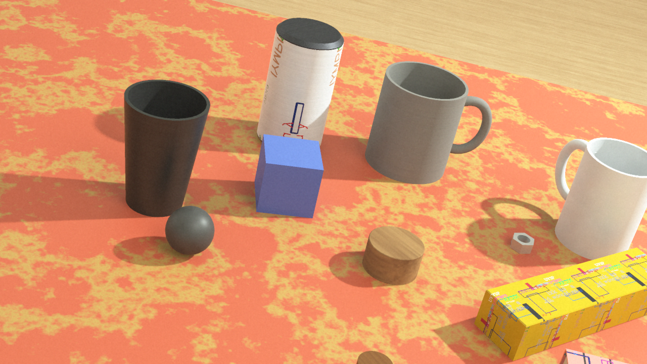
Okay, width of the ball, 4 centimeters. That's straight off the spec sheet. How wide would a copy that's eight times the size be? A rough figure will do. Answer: 32 centimeters
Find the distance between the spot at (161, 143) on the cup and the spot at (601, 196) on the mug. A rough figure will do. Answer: approx. 40 centimeters
